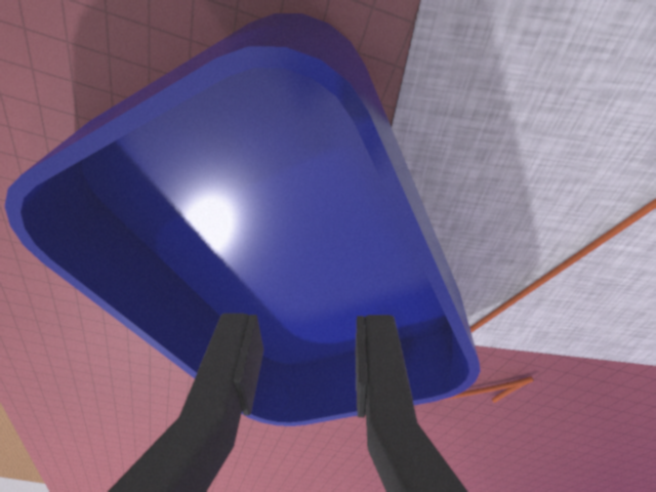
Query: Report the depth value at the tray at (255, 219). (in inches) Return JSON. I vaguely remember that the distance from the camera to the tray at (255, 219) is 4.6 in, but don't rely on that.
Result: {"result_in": 8.2}
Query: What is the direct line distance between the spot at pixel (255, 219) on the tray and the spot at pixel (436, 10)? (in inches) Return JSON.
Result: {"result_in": 5}
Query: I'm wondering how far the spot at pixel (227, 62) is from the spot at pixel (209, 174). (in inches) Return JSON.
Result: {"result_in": 3.4}
